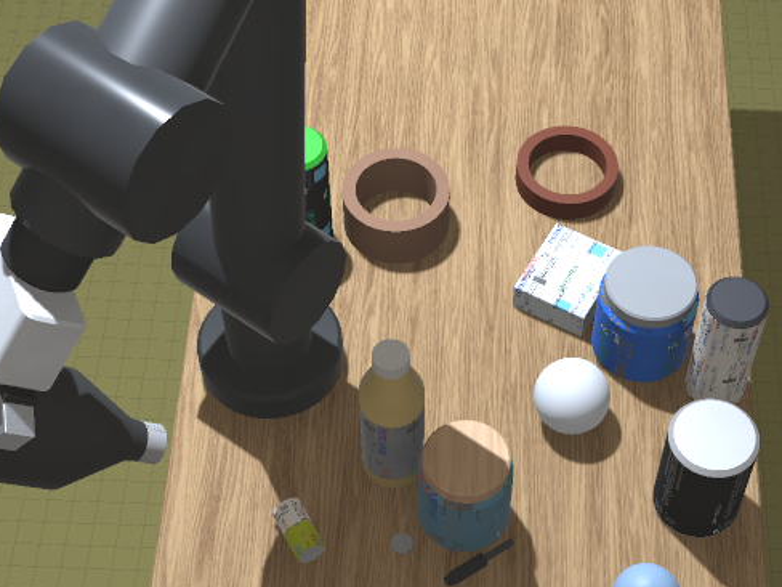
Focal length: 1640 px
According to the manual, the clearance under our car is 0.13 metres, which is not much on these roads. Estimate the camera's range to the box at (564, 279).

1.5 metres

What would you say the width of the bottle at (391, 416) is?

0.05 metres

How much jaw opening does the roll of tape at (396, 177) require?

0.1 metres

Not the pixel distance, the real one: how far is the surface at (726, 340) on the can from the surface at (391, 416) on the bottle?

0.29 metres

